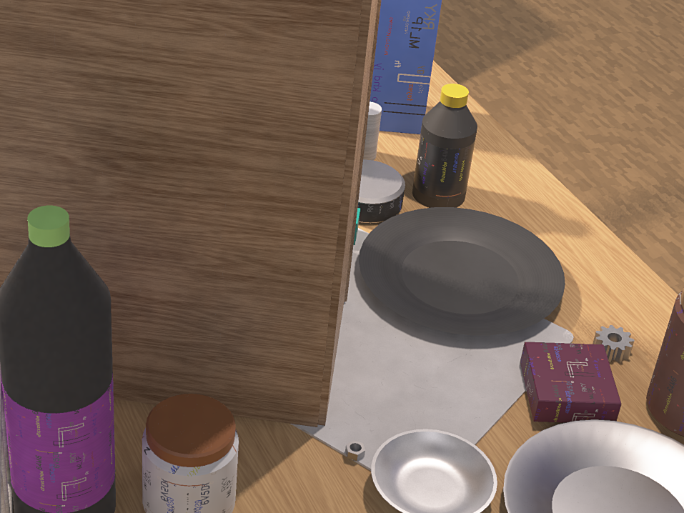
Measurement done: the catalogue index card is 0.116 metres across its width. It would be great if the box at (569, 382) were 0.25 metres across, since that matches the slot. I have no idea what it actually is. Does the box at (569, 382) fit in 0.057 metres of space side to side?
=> No
